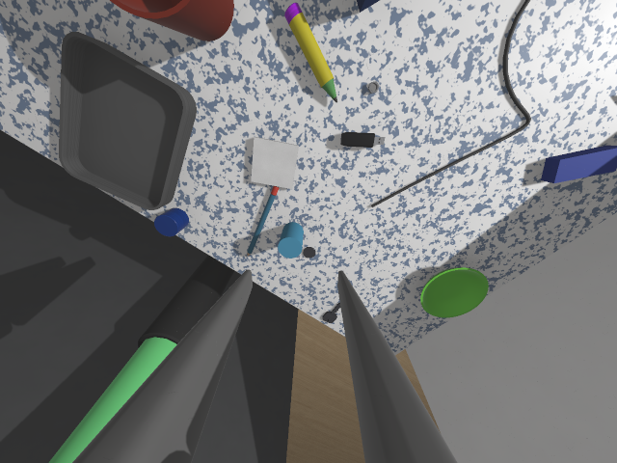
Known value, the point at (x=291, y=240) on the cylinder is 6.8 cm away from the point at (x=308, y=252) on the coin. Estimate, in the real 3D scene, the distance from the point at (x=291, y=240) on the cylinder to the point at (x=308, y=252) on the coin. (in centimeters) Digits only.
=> 6.8
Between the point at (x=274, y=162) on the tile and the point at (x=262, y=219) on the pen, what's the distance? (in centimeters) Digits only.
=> 8
